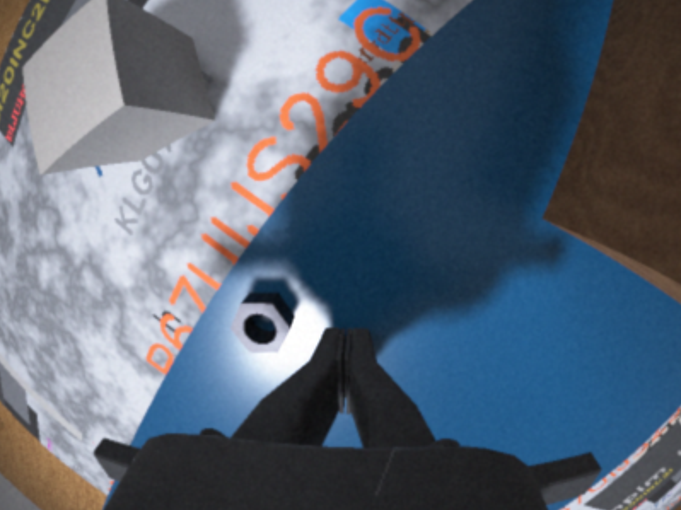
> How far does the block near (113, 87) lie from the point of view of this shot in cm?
4.5 cm.
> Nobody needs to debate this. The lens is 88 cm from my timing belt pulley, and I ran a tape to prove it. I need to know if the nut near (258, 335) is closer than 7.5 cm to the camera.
No.
